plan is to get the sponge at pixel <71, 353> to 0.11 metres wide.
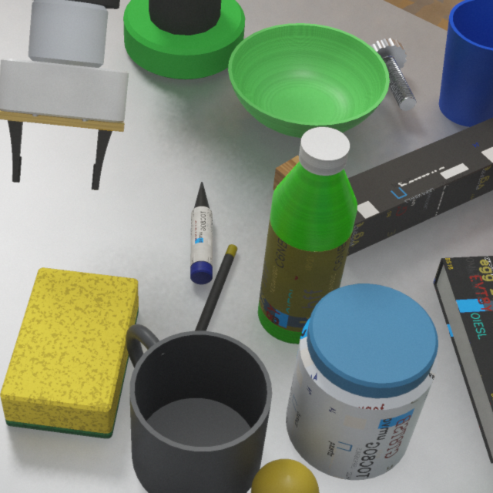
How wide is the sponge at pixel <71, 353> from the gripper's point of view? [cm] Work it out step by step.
Distance from the camera ≈ 66.6 cm
Edge pixels: (16, 340), (127, 363)
Size in pixels = √((127 - 16)² + (363 - 340)²) = 113 px
Focal length ≈ 980 px
Actual size = distance from the camera · size in pixels / focal length = 66.6 · 113 / 980 = 7.7 cm
